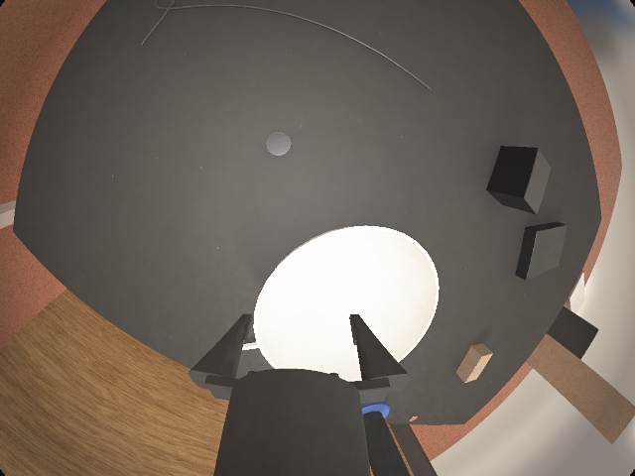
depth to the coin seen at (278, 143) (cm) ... 23
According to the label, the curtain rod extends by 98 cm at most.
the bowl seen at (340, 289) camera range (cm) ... 28
